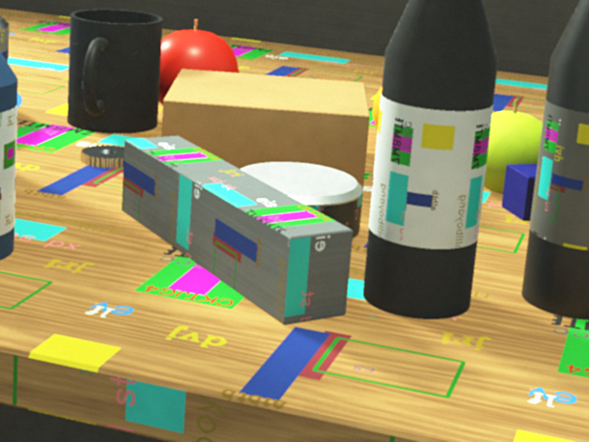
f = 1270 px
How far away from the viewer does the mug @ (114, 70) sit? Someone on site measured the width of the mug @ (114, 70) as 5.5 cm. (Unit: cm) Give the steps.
Real size ≈ 5.5 cm (given)
Opposite edges: (68, 69), (159, 73)
Size in pixels = √((159 − 68)² + (73 − 69)²) = 91 px
Depth = focal length × real size ÷ size in pixels = 1270 × 5.5 ÷ 91 = 76.8 cm
